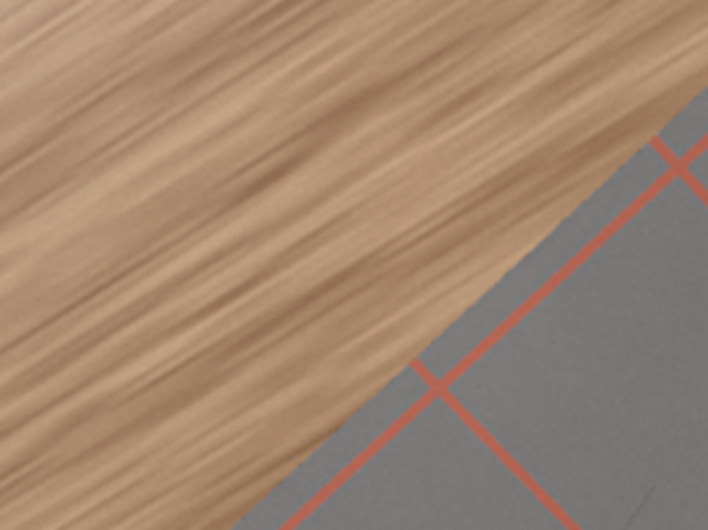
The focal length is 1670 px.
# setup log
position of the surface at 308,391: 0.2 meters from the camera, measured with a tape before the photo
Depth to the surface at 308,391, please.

0.2 meters

